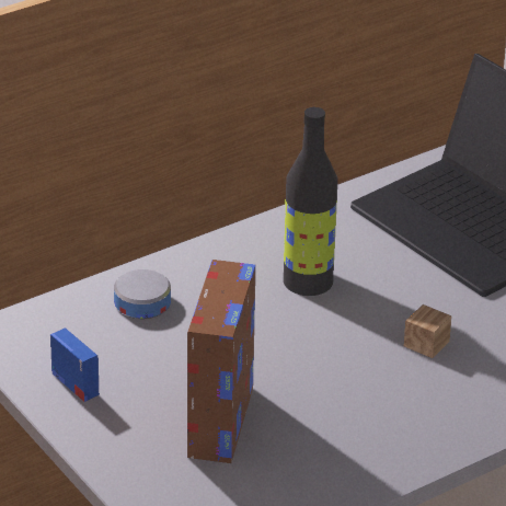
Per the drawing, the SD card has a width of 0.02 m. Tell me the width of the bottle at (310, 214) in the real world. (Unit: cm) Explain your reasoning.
Distance from the camera ≈ 325.7 cm
Edges: (286, 200), (337, 202)
Size in the image = √((337 - 286)² + (202 - 200)²) = 51 px
Focal length ≈ 2220 px
Real size = distance from the camera · size in the image / focal length = 325.7 · 51 / 2220 = 7.5 cm
